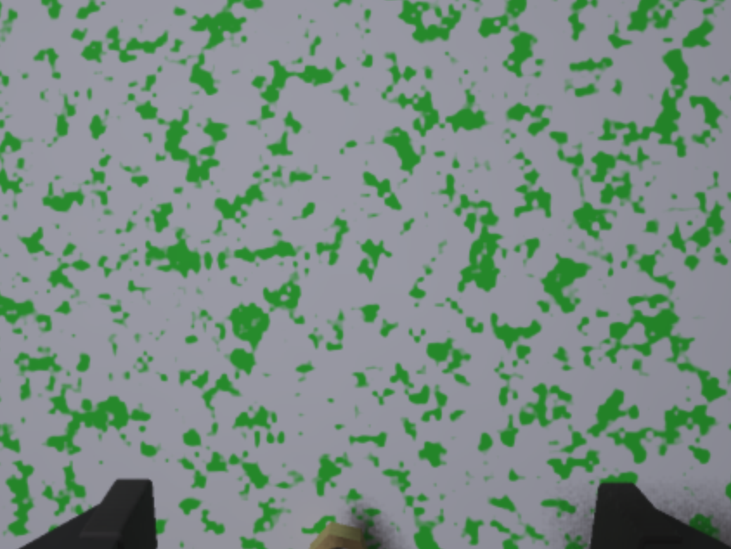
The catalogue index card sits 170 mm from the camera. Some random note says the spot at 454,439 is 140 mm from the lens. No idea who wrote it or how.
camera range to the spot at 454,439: 197 mm
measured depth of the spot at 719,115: 197 mm
